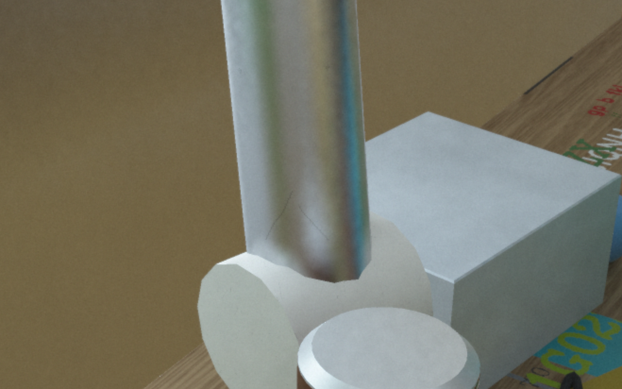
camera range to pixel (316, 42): 39.5 cm.
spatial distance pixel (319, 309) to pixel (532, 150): 26.4 cm.
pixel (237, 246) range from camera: 101.5 cm.
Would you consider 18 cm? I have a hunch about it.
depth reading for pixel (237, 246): 101.5 cm.
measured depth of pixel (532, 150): 65.1 cm.
